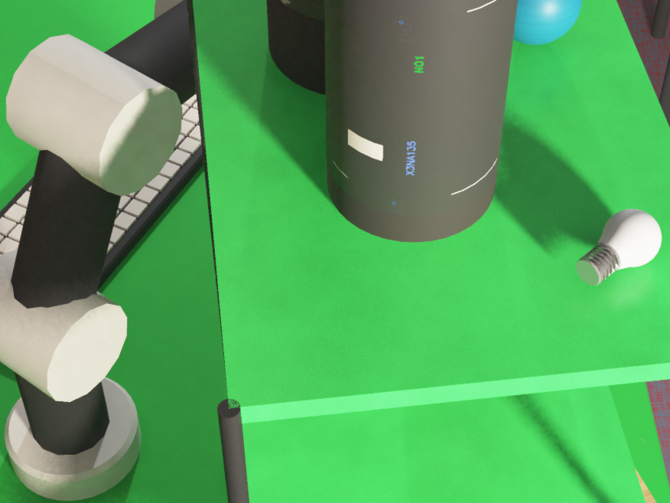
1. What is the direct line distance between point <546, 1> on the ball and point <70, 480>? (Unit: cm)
about 63.2cm
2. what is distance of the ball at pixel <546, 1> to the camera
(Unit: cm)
about 58cm
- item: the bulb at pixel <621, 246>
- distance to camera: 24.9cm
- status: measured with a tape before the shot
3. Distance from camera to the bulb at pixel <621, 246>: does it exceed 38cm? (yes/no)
no
